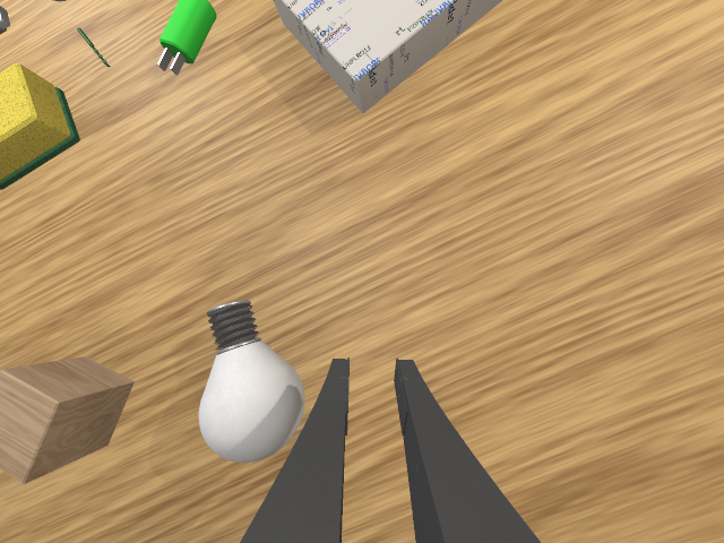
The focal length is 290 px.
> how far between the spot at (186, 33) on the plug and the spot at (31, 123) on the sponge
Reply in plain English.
As the crow flies, the spot at (186, 33) on the plug to the spot at (31, 123) on the sponge is 134 mm.
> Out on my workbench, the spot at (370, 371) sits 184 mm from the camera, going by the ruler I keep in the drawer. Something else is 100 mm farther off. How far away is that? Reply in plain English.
That would be 284 mm.
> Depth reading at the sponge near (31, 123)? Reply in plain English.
The sponge near (31, 123) sits 215 mm from the camera.
